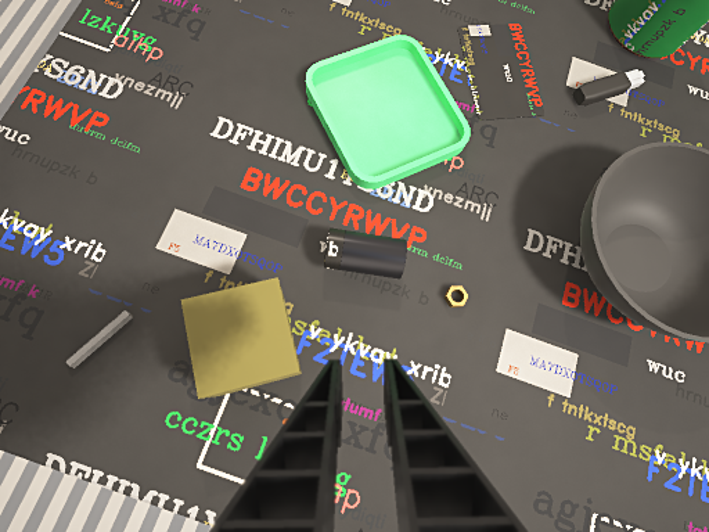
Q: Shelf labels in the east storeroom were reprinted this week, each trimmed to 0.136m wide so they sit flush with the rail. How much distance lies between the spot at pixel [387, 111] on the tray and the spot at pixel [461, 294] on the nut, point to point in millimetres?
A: As the crow flies, the spot at pixel [387, 111] on the tray to the spot at pixel [461, 294] on the nut is 144 millimeters.
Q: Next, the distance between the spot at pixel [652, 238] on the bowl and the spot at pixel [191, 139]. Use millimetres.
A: The segment joining the spot at pixel [652, 238] on the bowl and the spot at pixel [191, 139] has a length of 336 millimeters.
